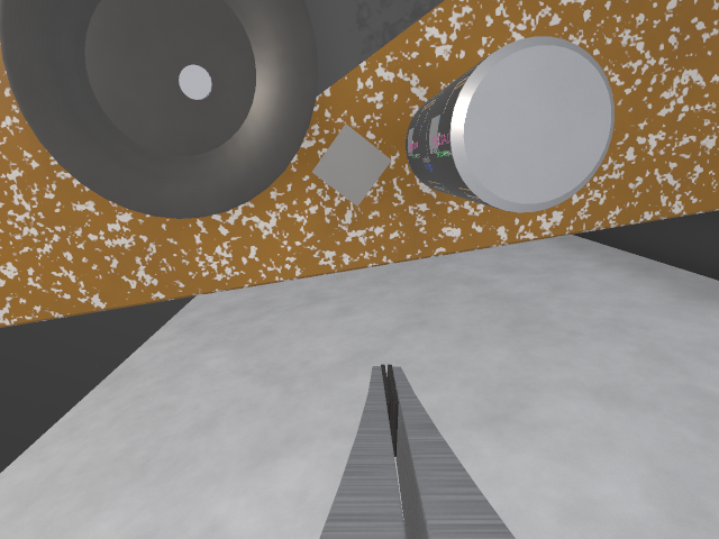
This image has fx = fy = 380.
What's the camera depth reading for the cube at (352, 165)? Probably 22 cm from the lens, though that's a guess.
Around 23.3 cm.
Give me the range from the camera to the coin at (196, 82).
Close to 24.2 cm.
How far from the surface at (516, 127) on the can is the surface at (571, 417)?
About 27.5 cm apart.
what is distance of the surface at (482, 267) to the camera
I'd say 73.2 cm.
